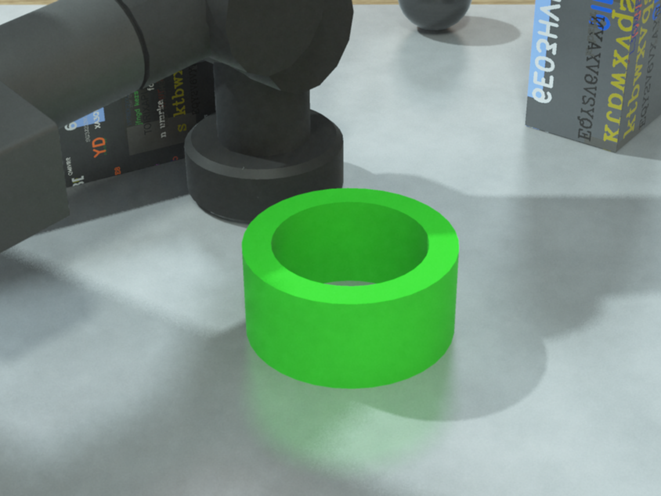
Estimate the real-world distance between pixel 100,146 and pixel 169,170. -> 1.8 in
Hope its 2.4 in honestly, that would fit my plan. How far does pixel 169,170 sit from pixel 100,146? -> 1.8 in
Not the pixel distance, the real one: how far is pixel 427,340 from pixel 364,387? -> 1.4 in
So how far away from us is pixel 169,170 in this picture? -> 29.9 in
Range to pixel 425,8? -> 35.8 in
